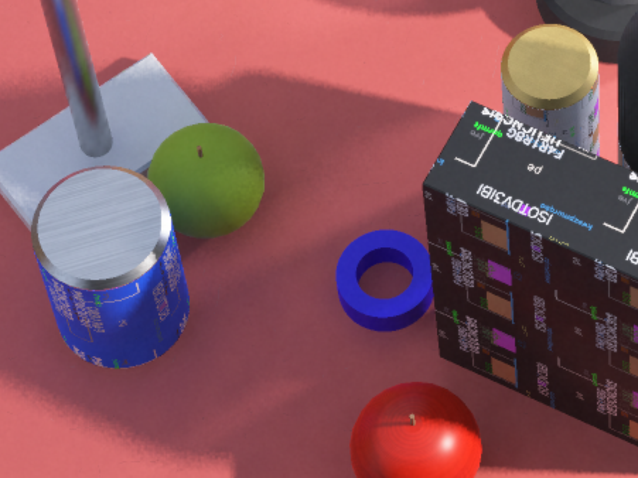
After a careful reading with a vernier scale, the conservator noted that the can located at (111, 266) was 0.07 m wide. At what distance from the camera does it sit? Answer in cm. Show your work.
Real size ~ 7.0 cm (your figure)
Opposite edges: (45, 284), (176, 251)
Size in pixels = sqrt((176 - 45)**2 + (284 - 251)**2) = 135 px
Focal length ~ 3640 px
Distance = focal length * real size / size in pixels = 3640 * 7.0 / 135 = 188.7 cm
